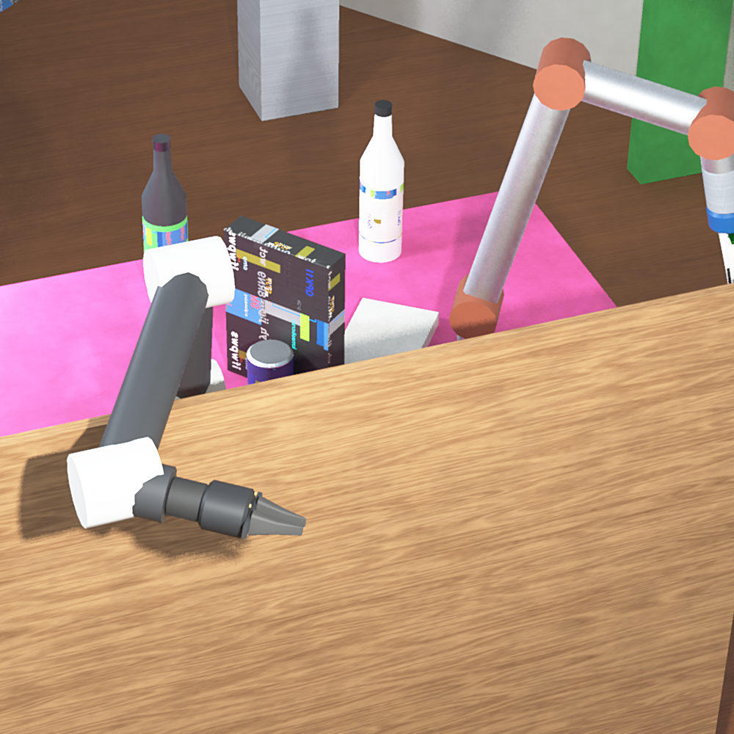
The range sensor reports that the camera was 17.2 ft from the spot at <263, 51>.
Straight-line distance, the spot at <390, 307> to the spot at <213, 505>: 3 ft.
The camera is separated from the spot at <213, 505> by 8.3 ft.
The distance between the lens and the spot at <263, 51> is 17.2 ft.
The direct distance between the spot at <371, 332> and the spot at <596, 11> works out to 7.4 ft.
